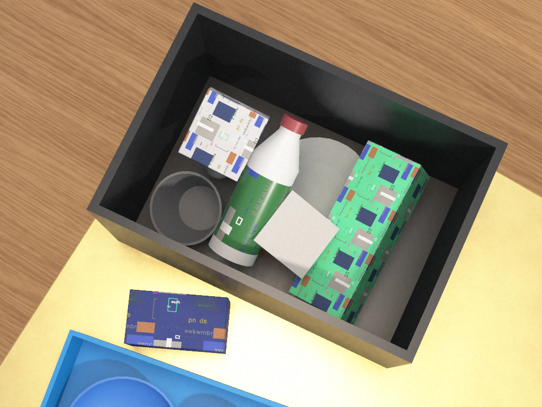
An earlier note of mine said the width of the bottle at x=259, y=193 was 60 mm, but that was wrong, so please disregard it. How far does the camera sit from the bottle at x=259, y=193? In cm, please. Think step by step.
True size ≈ 5.5 cm
Endpoints: (240, 177), (284, 199)
Size in pixels = √((284 − 240)² + (199 − 177)²) = 49 px
Focal length ≈ 970 px
Distance = focal length × true size / size in pixels = 970 × 5.5 / 49 = 108.9 cm
